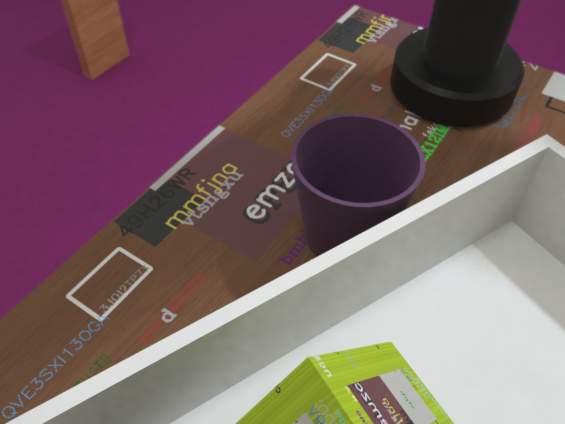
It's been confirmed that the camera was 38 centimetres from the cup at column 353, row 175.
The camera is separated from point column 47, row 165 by 149 centimetres.
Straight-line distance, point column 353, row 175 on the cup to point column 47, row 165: 130 centimetres.
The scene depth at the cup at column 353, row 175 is 38 centimetres.
